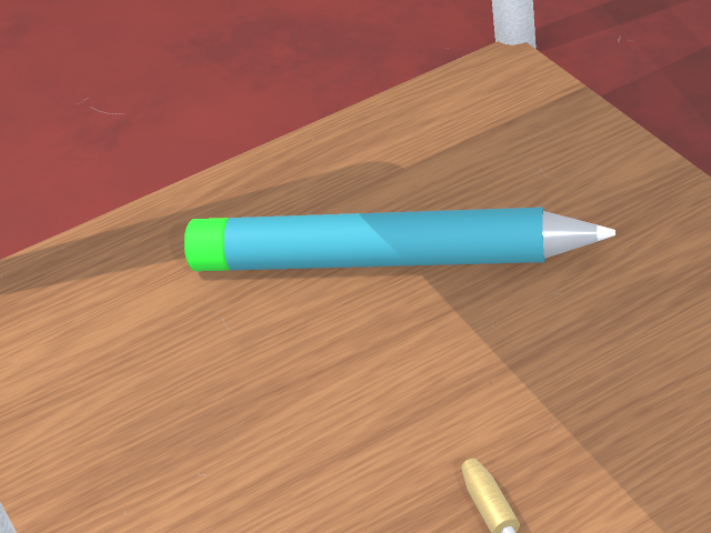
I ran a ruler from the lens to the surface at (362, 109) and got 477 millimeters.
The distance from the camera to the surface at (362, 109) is 477 millimeters.
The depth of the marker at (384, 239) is 399 millimeters.
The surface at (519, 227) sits 392 millimeters from the camera.
